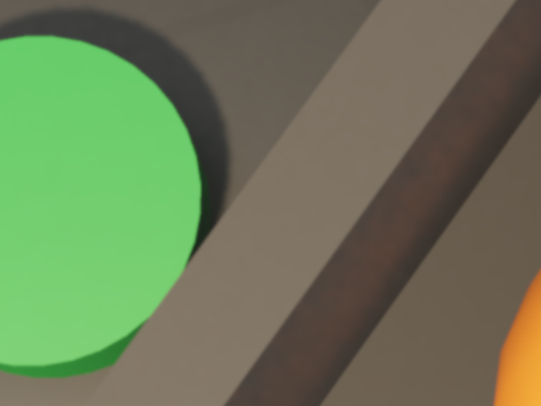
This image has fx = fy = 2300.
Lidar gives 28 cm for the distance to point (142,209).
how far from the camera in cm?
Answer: It's 28 cm away.
